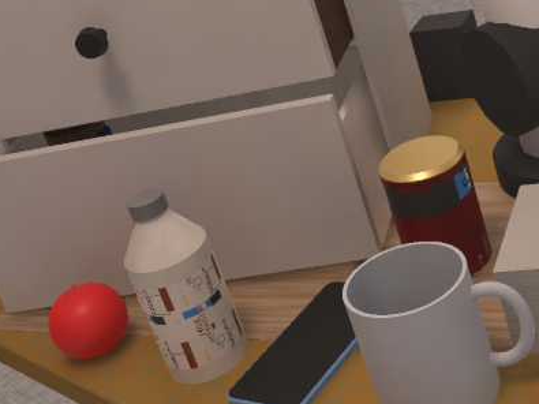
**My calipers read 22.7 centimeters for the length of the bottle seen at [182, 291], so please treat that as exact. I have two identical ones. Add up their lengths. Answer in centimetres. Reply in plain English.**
That would be 45.4 centimeters.

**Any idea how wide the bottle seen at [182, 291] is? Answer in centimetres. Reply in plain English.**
8.9 centimeters wide.

